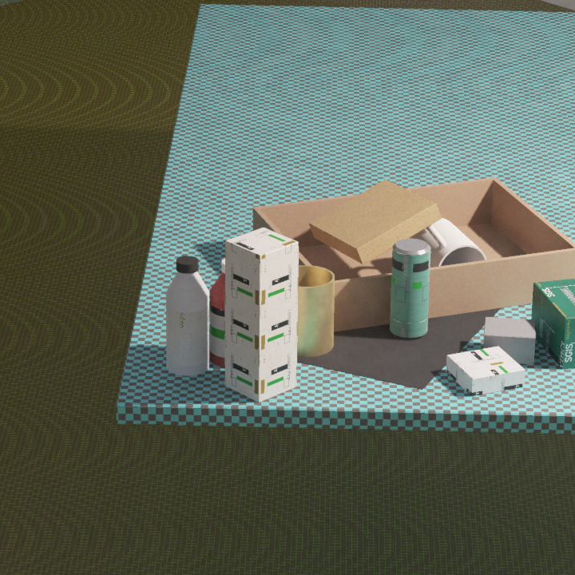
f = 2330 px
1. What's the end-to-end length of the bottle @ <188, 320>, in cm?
16
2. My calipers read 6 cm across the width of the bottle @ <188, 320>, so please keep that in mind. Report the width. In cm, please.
6
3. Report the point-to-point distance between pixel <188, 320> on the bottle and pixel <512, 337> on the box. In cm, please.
47
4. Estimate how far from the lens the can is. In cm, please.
342
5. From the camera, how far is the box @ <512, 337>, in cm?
337
